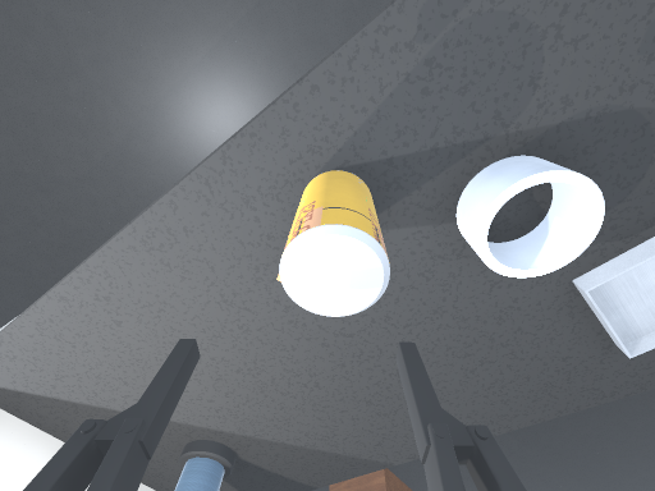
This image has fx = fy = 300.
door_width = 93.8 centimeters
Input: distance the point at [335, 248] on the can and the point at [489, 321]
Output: 26.9 centimeters
